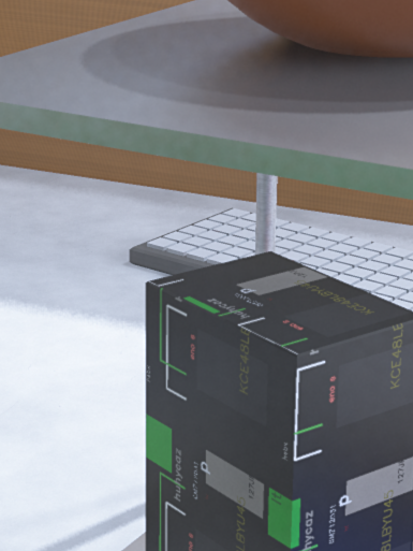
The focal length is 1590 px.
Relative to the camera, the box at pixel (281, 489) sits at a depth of 23.7 inches.
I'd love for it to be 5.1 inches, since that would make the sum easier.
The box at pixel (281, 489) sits 23.7 inches from the camera.
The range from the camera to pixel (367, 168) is 19.3 inches.
